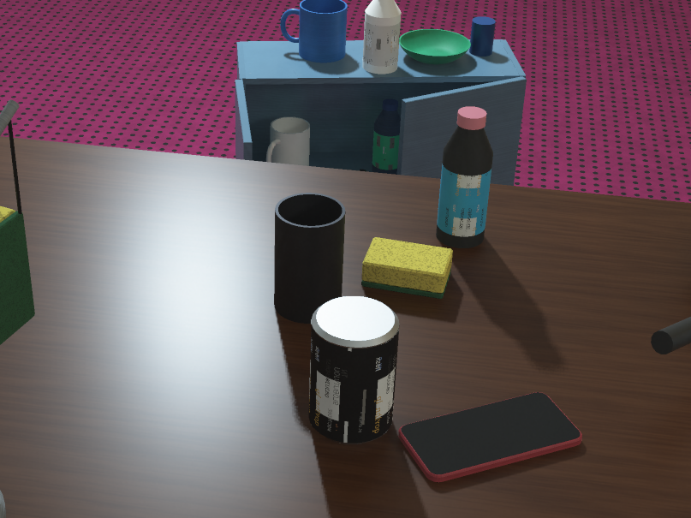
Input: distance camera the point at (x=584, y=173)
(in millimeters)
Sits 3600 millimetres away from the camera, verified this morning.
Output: 3600
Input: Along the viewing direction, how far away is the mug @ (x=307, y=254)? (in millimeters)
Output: 1195
